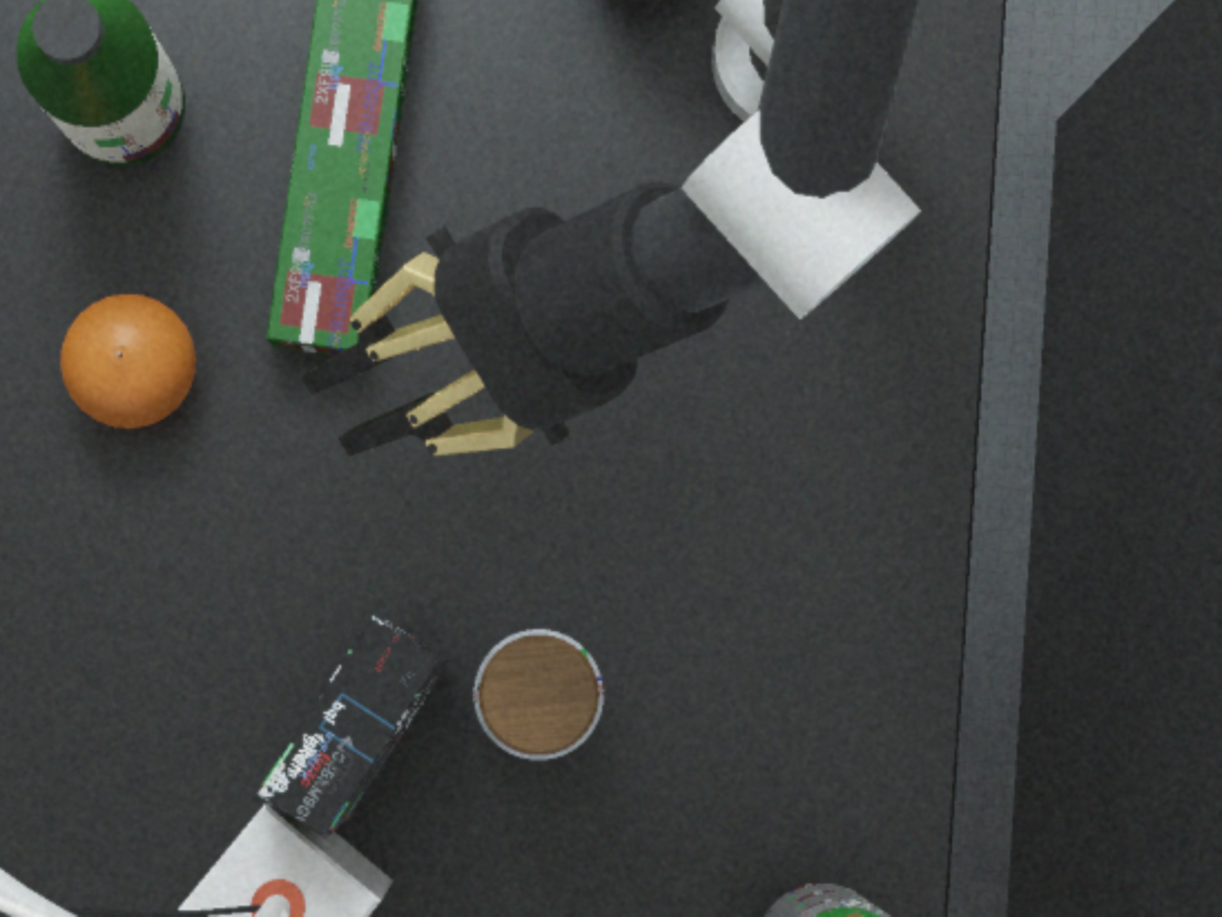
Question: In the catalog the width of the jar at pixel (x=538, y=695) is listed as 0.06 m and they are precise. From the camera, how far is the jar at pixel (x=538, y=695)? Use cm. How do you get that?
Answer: Actual size = 6.0 cm, as given
Opposite edges: (476, 695), (603, 695)
Size in pixels = 603 − 476 = 127 px
Focal length ≈ 3130 px
Distance from the camera = focal length × actual size / size in pixels = 3130 × 6.0 / 127 = 147.9 cm
